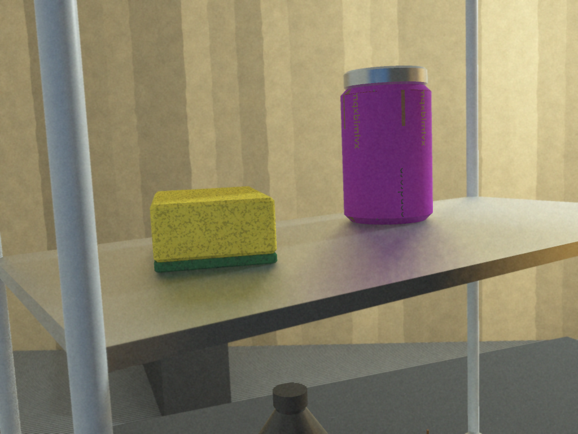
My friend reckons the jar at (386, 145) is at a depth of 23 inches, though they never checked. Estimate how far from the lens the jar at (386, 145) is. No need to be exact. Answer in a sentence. The distance from the camera to the jar at (386, 145) is 19 inches.
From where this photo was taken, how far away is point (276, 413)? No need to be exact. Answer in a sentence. Measured from the camera, point (276, 413) is 20 inches away.
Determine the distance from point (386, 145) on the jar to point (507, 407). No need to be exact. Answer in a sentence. A straight line from point (386, 145) on the jar to point (507, 407) would be 20 inches long.
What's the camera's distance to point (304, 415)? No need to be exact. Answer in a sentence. Along the camera's viewing axis, point (304, 415) is 20 inches out.
